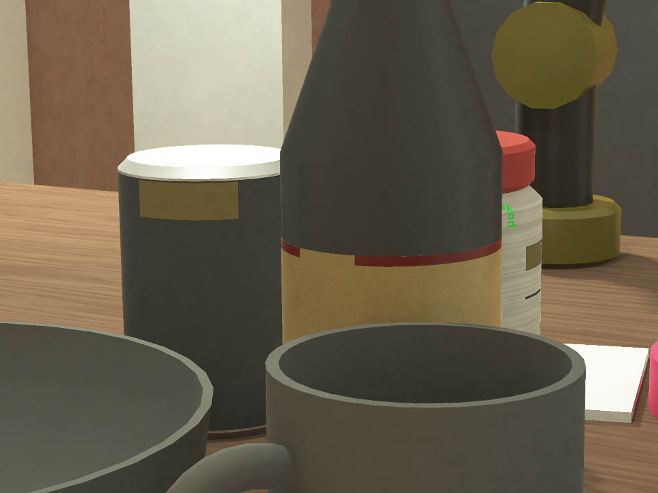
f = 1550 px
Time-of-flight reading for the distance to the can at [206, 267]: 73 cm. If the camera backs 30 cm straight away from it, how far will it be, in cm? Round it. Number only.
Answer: 103
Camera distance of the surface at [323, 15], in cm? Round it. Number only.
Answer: 501
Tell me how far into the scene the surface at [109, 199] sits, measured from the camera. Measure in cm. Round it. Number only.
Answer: 145
